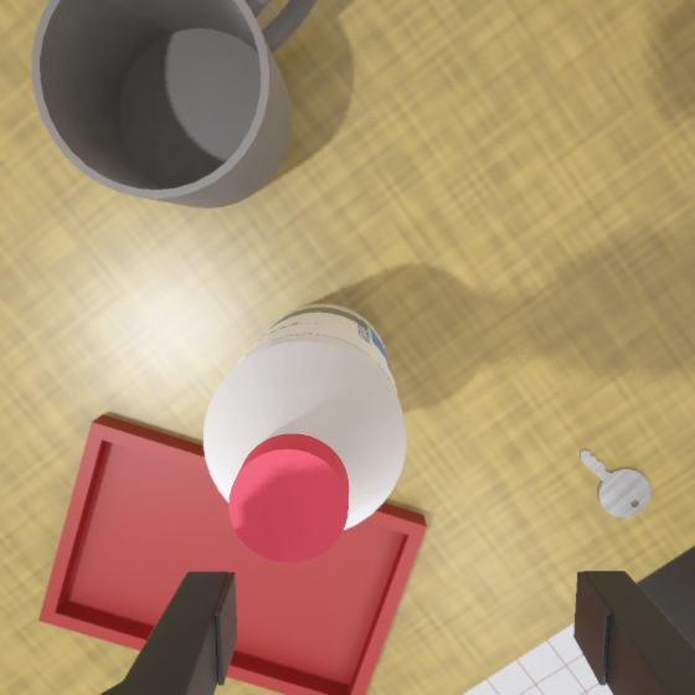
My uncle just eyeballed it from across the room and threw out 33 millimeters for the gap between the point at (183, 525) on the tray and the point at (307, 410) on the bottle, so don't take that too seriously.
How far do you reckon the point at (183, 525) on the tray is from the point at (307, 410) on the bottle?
192 millimeters
